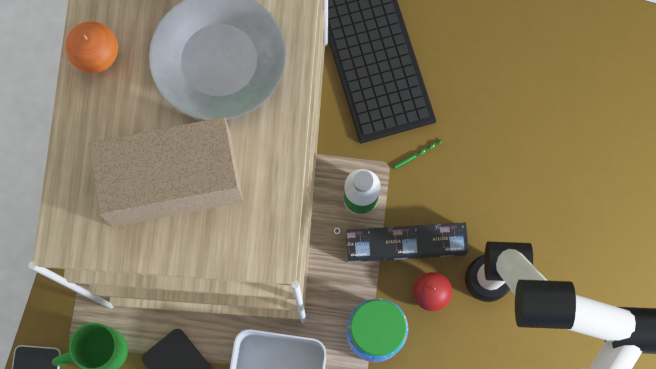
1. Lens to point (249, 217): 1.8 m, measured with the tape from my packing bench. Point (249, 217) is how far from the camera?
1.8 m.
